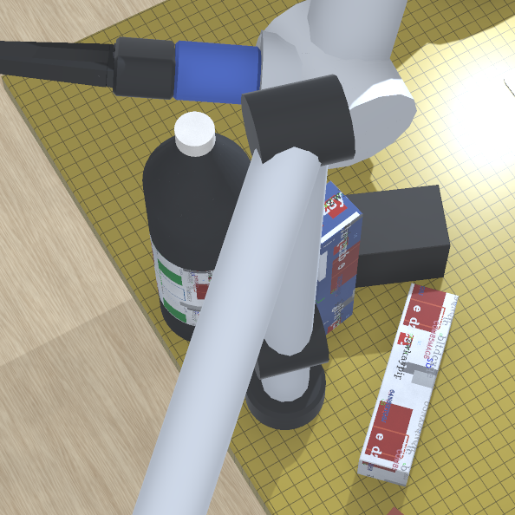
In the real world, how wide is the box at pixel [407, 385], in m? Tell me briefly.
Looks like 0.04 metres.
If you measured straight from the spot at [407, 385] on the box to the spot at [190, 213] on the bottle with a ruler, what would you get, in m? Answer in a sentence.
I'd say 0.28 metres.
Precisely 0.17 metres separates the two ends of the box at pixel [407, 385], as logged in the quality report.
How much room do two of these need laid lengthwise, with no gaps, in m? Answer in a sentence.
It works out to 0.34 metres.
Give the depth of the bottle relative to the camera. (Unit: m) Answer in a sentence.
The camera is 1.23 metres from the bottle.
